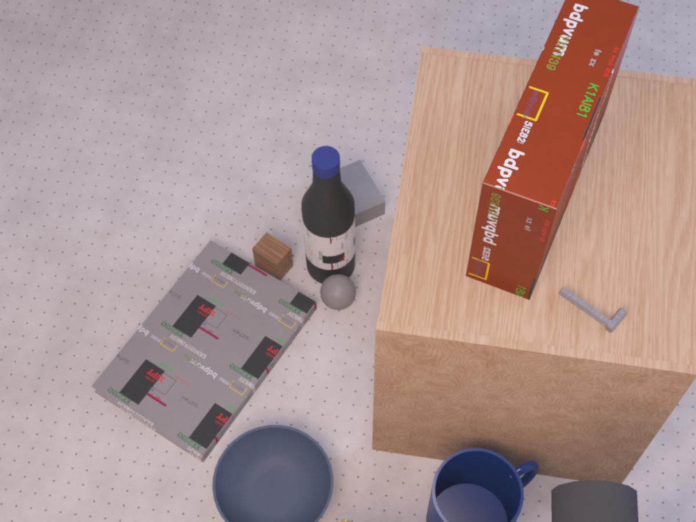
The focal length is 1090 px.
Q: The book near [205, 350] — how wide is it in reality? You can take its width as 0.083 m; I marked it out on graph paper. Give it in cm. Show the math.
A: Actual span ≈ 8.3 cm, as given
There's nothing to calculate: the width is 8.3 cm.
